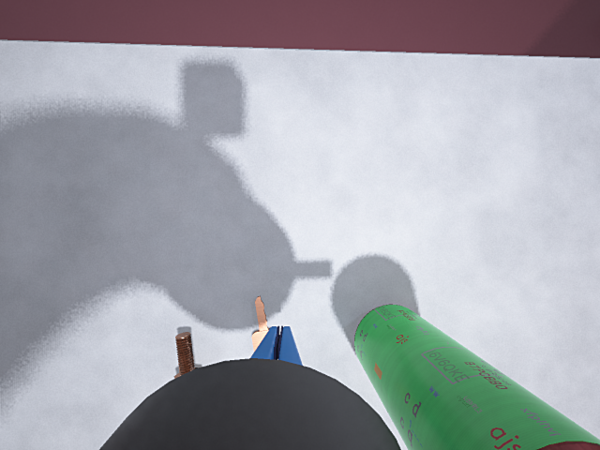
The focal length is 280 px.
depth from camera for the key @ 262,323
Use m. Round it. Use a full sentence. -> The key @ 262,323 is at a depth of 0.2 m.
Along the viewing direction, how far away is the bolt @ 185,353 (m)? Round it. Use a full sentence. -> The bolt @ 185,353 has a depth from the camera of 0.18 m.
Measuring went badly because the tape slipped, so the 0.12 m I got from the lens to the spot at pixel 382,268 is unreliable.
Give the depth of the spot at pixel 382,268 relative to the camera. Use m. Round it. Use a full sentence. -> The camera depth at the spot at pixel 382,268 is 0.2 m.
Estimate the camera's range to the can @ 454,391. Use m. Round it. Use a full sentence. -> Relative to the camera, the can @ 454,391 sits at a depth of 0.1 m.
